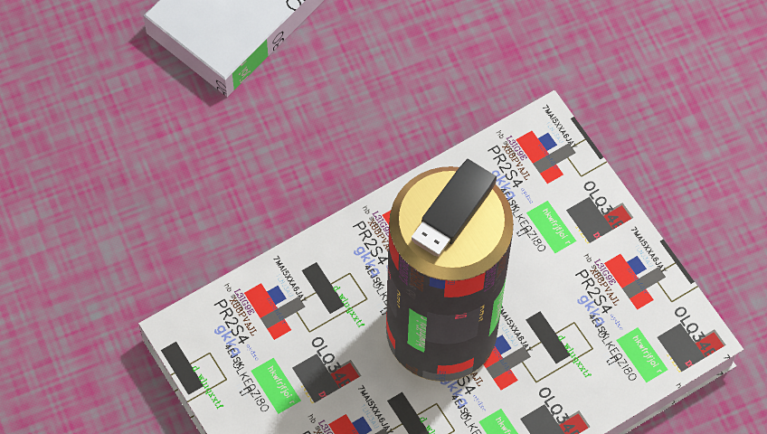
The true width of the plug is 1.7 cm.
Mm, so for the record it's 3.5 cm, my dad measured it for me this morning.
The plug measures 3.5 cm across.
